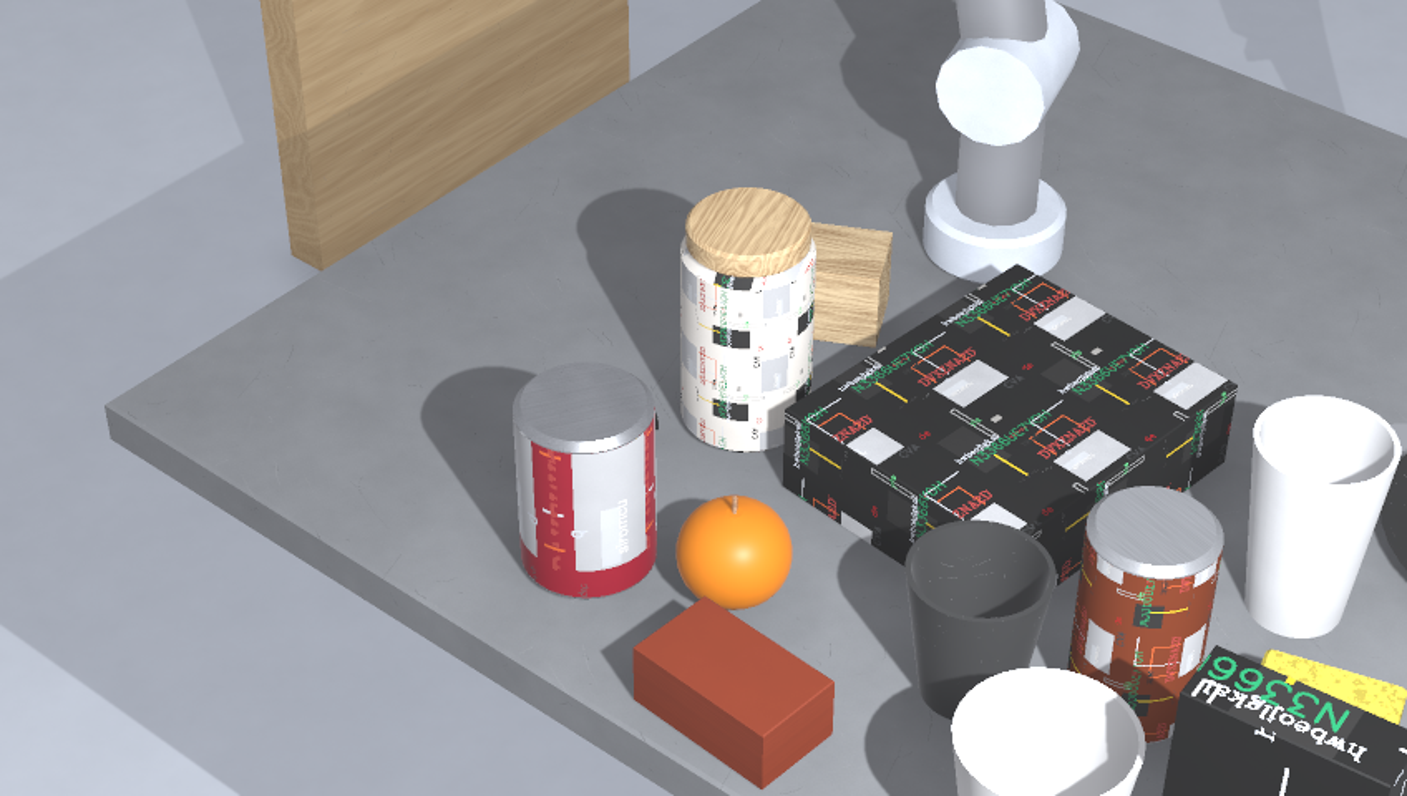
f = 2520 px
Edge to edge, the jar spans 0.07 meters.
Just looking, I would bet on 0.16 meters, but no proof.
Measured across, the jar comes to 0.07 meters.
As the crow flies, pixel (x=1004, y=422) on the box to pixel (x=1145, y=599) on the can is 0.2 meters.
